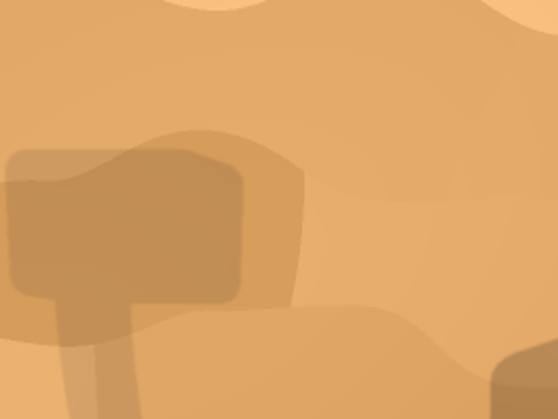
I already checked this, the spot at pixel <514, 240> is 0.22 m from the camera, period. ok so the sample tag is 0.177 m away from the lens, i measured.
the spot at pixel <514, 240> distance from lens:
0.22 m
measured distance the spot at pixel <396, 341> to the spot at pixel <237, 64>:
0.112 m
